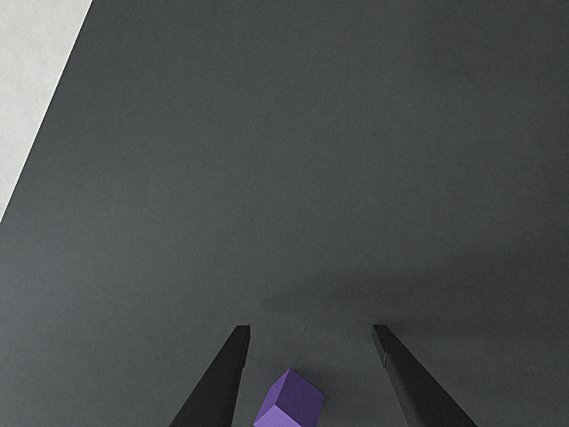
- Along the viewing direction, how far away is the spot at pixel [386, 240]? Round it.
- about 15 cm
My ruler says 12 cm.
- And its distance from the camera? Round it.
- 12 cm
